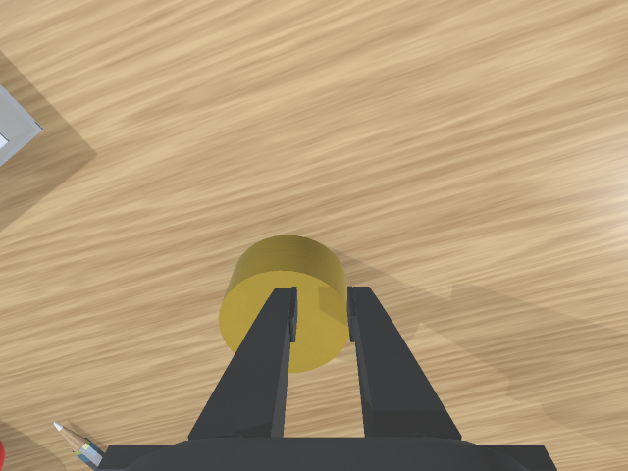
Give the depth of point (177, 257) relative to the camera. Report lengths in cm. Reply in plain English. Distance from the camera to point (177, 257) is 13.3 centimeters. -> The depth at point (177, 257) is 13.3 centimeters.
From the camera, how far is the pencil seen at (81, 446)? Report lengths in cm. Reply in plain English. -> Relative to the camera, the pencil seen at (81, 446) sits at a depth of 17.5 centimeters.
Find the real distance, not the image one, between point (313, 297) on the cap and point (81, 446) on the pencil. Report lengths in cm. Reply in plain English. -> Measured in 3D, the distance from point (313, 297) on the cap to point (81, 446) on the pencil is 14.6 centimeters.
